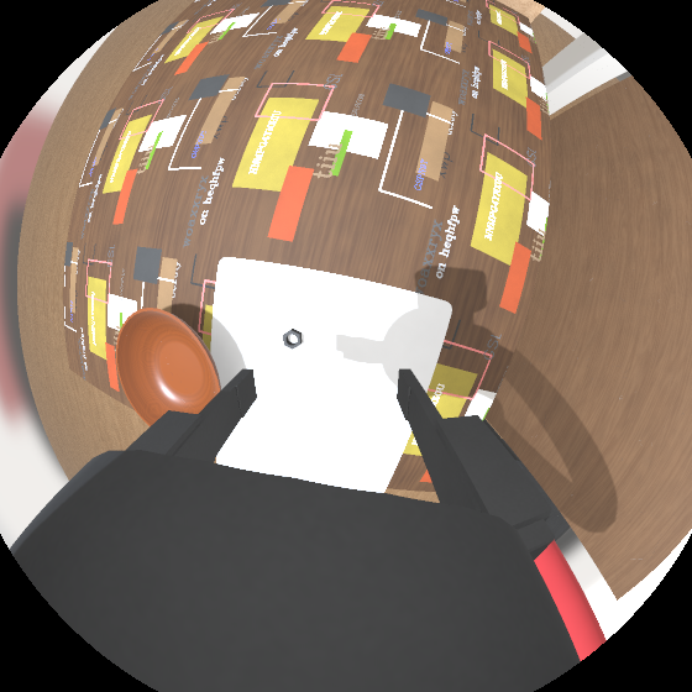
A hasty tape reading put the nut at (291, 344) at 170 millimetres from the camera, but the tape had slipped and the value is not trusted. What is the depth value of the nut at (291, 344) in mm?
Around 226 millimetres
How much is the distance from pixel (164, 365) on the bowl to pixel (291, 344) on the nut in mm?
Around 164 millimetres
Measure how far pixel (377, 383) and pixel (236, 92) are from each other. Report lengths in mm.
Around 372 millimetres
